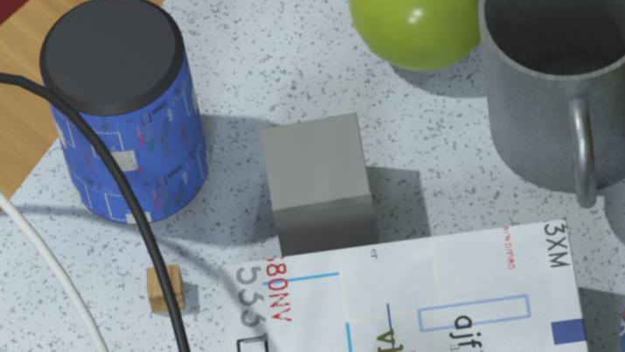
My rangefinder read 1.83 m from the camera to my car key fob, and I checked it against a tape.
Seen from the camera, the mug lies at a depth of 1.79 m.
